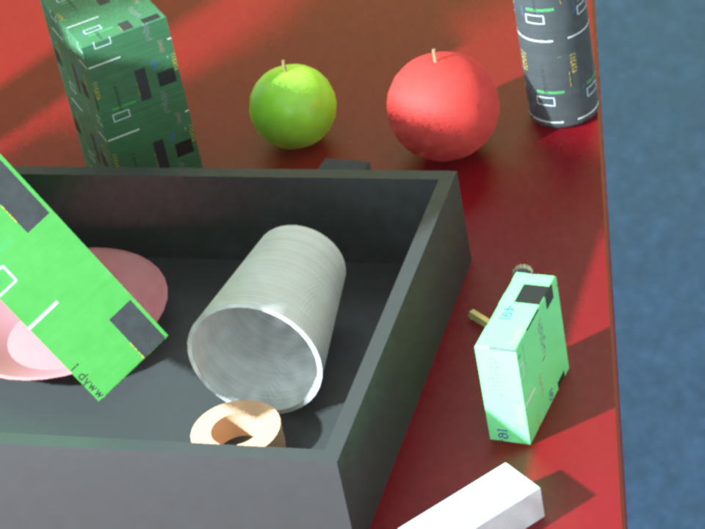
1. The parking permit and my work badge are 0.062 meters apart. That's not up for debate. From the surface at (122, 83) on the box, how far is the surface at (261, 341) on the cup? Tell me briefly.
I'd say 0.24 meters.
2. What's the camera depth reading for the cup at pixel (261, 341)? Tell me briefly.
1.47 meters.
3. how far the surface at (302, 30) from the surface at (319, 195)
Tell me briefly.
About 0.36 meters, straight-line.
